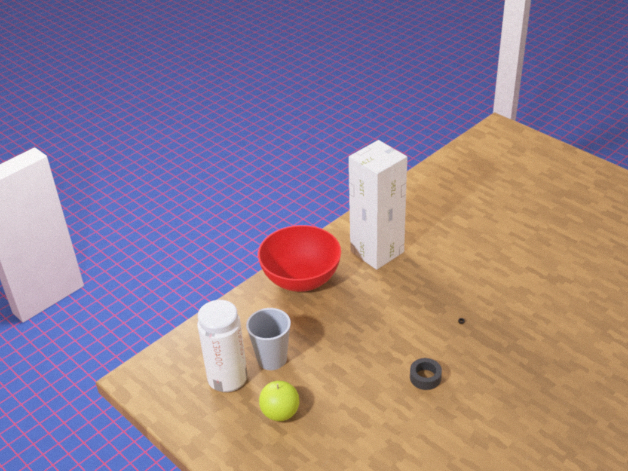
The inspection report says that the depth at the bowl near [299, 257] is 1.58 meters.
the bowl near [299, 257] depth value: 1.58 meters
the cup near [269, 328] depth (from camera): 1.4 meters
